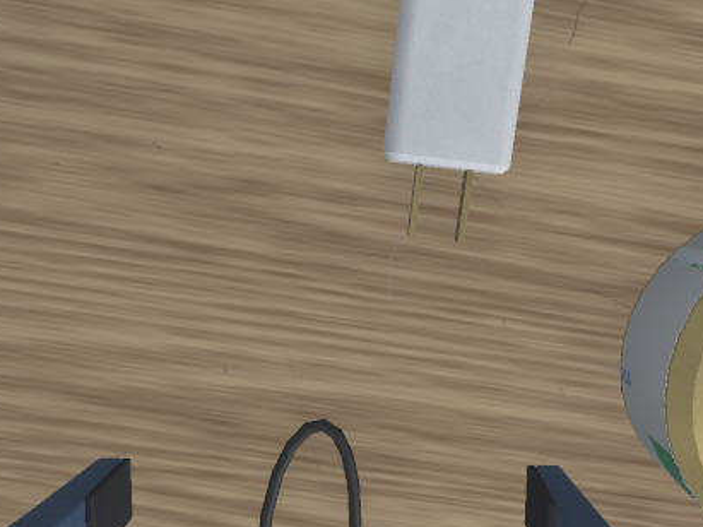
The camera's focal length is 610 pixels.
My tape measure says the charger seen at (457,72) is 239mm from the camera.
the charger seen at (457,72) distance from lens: 239mm.
